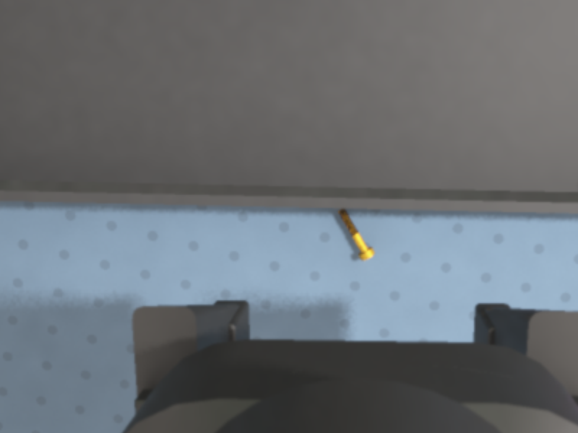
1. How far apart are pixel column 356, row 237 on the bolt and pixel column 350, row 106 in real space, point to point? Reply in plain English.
About 4.5 centimeters, straight-line.
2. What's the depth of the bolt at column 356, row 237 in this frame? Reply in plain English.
It's about 22.1 centimeters away.
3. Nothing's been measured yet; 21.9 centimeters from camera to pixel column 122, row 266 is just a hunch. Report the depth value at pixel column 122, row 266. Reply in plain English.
It's roughly 23.7 centimeters from the lens.
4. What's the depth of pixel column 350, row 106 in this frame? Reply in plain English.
The depth is 21.3 centimeters.
